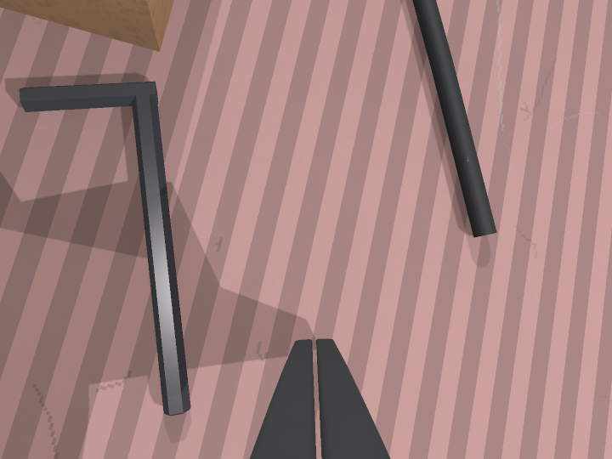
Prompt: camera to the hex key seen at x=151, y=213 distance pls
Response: ~10.6 cm

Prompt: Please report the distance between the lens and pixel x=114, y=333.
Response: ~10.6 cm

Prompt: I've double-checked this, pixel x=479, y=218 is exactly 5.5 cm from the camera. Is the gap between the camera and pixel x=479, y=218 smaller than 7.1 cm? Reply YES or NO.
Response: YES

